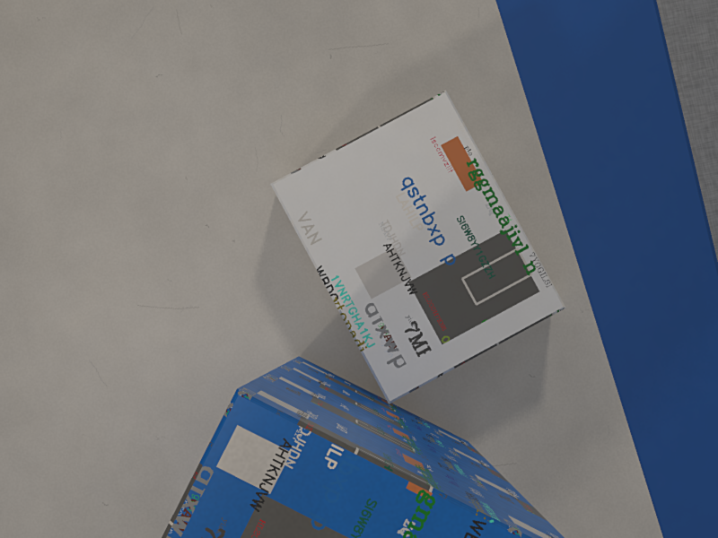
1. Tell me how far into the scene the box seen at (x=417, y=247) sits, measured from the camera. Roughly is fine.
Approx. 35 centimetres
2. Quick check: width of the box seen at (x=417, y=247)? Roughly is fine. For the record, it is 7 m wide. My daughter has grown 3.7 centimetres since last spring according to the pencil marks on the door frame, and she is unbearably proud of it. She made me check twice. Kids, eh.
I think there's been a mix-up: it looks like 7 centimetres, not 7 m.
